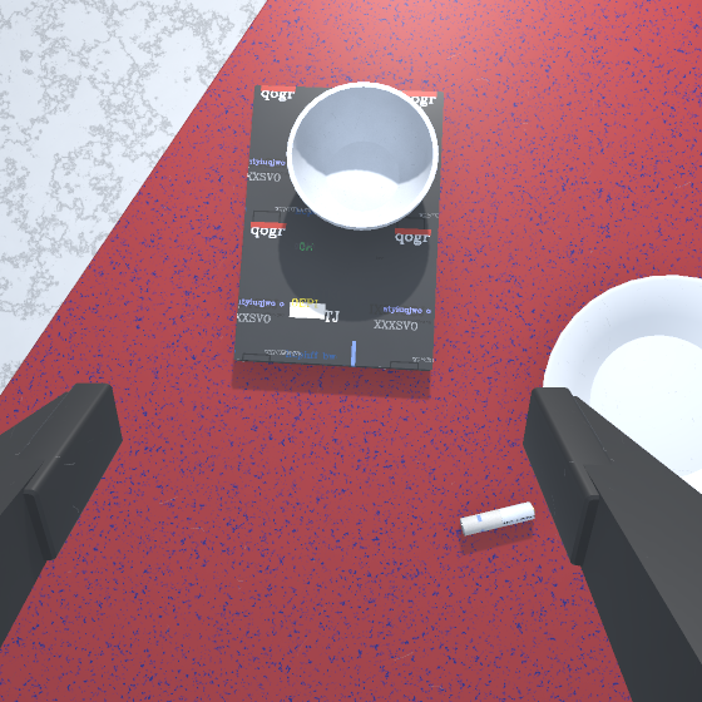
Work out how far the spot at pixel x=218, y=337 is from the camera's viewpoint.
around 39.7 cm
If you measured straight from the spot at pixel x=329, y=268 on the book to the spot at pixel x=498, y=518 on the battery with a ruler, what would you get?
around 18.5 cm
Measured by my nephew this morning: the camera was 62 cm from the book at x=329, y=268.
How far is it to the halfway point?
31 cm
